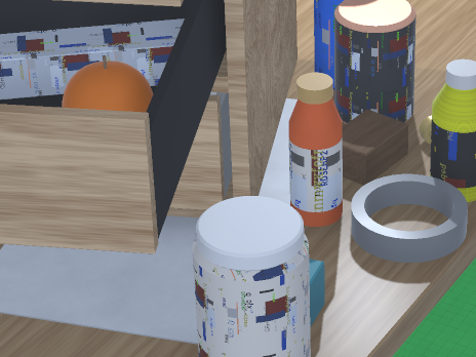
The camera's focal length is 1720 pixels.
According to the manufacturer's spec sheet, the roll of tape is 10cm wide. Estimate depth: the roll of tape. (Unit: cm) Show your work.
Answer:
Physical size = 10.0 cm (your figure)
Opposite edges: (351, 218), (467, 218)
Apparent size = 467 - 351 = 116 px
Distance from the camera = focal length × physical size / apparent size = 1720 × 10.0 / 116 = 148.3 cm
